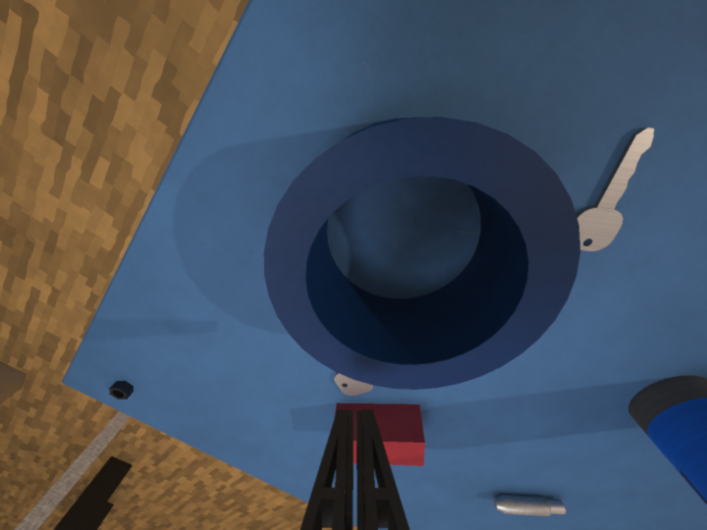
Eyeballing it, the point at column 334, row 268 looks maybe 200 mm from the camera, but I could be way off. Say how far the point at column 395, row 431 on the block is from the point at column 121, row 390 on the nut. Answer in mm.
201 mm.

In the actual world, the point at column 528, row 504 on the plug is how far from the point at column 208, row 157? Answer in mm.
344 mm.

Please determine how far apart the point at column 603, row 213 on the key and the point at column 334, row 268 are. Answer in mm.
126 mm.

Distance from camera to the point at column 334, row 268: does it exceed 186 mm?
No.

